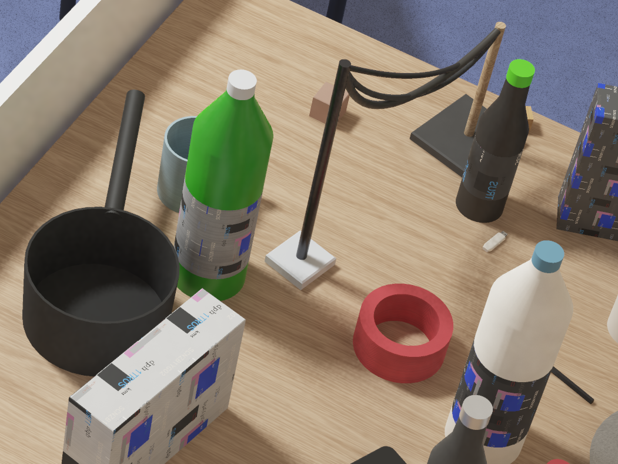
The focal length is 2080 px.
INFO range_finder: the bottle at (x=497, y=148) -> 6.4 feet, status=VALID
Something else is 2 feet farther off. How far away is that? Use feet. That comes to 8.4 feet.
